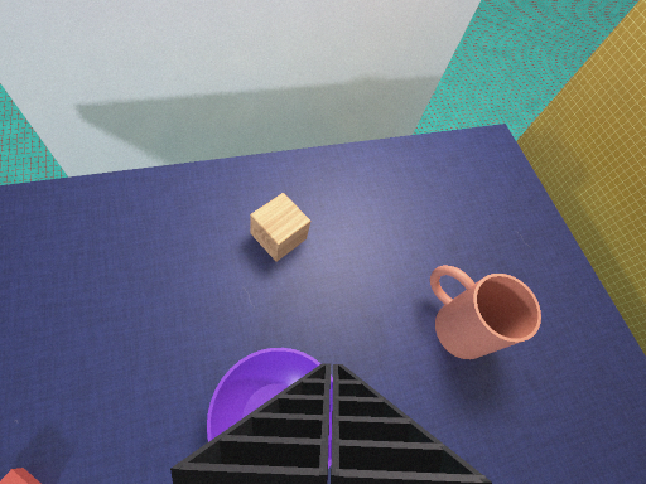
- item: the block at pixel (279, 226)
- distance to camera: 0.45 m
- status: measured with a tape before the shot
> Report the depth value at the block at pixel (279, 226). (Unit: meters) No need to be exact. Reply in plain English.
Seen from the camera, the block at pixel (279, 226) lies at a depth of 0.45 m.
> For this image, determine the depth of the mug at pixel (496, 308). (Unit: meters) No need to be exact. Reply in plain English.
In camera coordinates, the mug at pixel (496, 308) has a depth of 0.46 m.
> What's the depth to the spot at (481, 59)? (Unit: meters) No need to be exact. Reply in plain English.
The spot at (481, 59) is at a depth of 1.88 m.
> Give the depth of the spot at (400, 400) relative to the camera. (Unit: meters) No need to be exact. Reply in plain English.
In camera coordinates, the spot at (400, 400) has a depth of 0.43 m.
